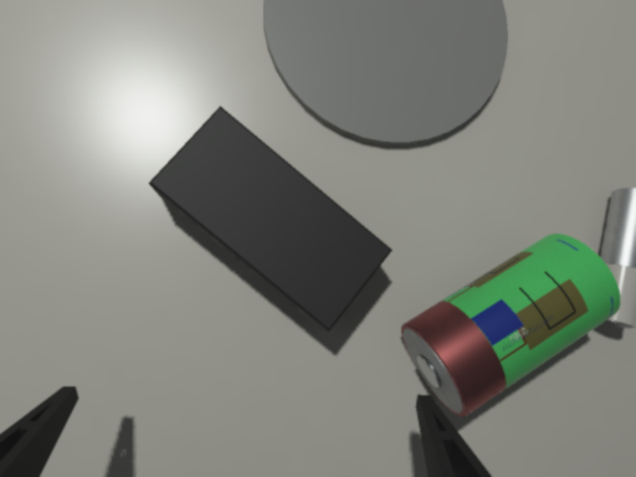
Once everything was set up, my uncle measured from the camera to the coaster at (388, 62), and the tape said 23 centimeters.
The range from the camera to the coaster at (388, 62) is 23 centimeters.
